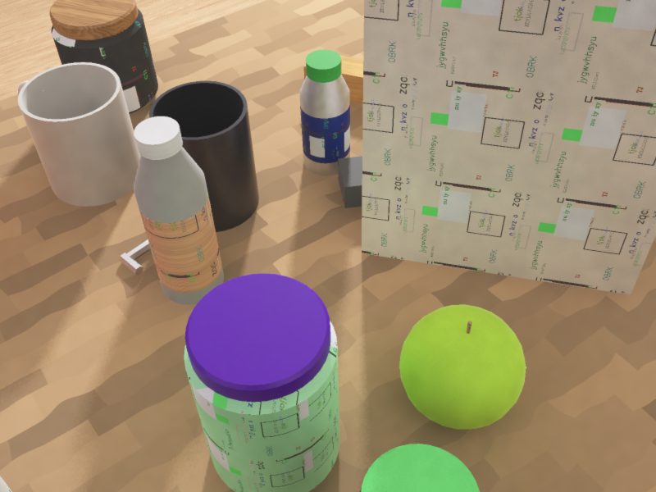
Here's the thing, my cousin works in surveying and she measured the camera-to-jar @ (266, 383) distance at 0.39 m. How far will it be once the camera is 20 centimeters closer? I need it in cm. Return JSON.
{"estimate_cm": 19}
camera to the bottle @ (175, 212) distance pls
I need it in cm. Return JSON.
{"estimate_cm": 52.6}
